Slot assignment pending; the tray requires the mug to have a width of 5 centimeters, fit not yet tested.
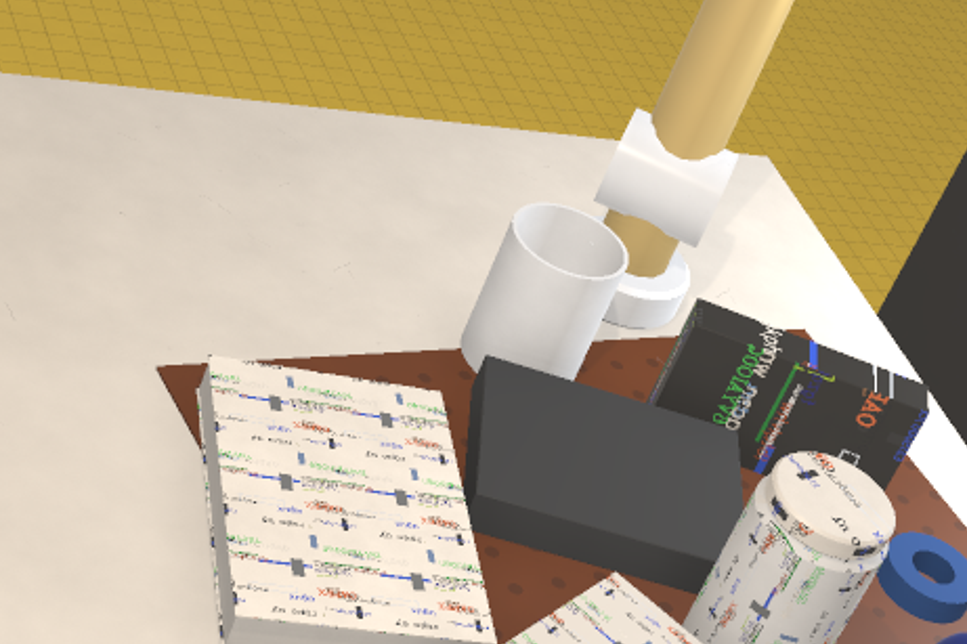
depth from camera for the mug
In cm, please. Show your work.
Real size ~ 7.9 cm
Edge pixels: (490, 274), (599, 322)
Size in the image = sqrt((599 - 490)**2 + (322 - 274)**2) = 119 px
Focal length ~ 2270 px
Depth = focal length * real size / size in the image = 2270 * 7.9 / 119 = 150.7 cm
